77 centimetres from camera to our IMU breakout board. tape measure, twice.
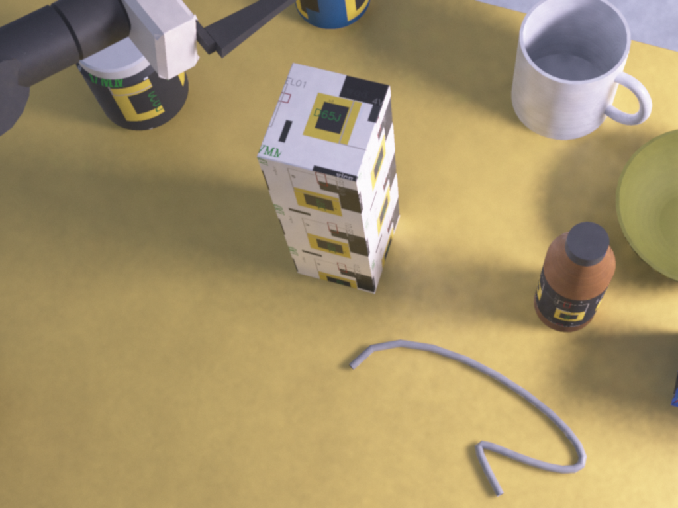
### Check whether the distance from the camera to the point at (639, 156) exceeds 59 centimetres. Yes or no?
Yes

